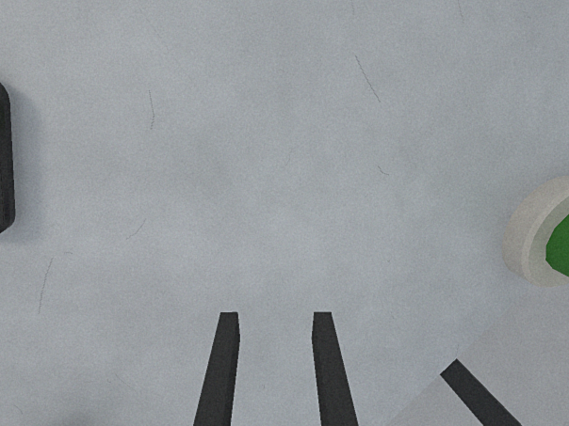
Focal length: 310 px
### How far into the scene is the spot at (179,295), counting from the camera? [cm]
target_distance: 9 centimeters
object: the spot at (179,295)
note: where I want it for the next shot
20 centimeters.

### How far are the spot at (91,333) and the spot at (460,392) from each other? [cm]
156.1 centimeters.

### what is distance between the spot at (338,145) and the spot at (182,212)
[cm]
10.1 centimeters.

